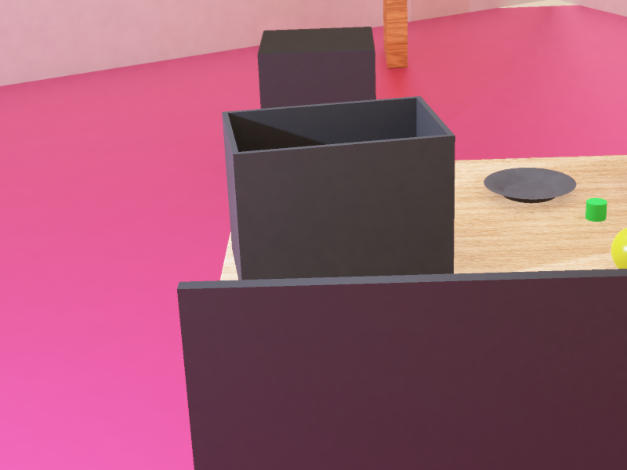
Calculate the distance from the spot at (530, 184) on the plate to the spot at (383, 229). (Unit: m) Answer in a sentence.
Between the spot at (530, 184) on the plate and the spot at (383, 229), the distance is 0.48 metres.
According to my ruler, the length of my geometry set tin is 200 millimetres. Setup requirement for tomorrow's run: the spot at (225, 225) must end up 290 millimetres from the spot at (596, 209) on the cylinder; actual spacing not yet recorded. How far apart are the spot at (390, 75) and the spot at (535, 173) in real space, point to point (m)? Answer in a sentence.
A straight line from the spot at (390, 75) to the spot at (535, 173) would be 3.06 metres long.
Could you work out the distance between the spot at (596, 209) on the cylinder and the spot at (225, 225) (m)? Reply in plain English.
Straight-line distance, the spot at (596, 209) on the cylinder to the spot at (225, 225): 1.8 metres.
